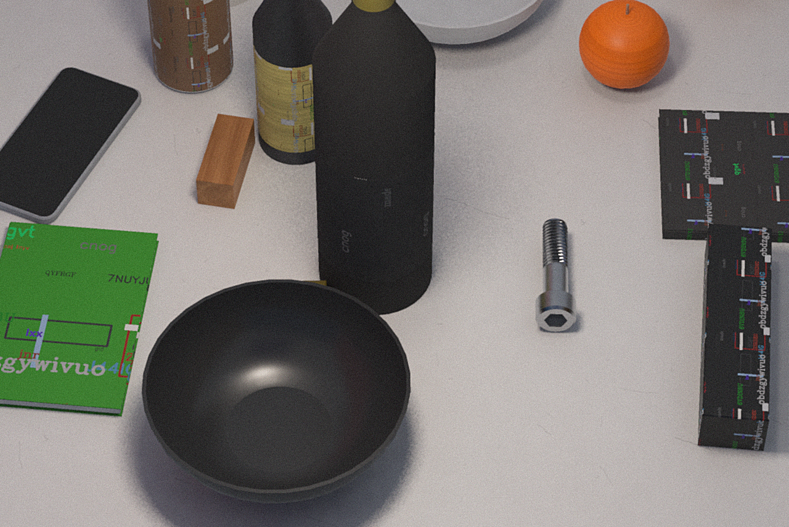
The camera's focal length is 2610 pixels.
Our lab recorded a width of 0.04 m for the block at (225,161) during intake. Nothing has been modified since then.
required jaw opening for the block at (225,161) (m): 0.04
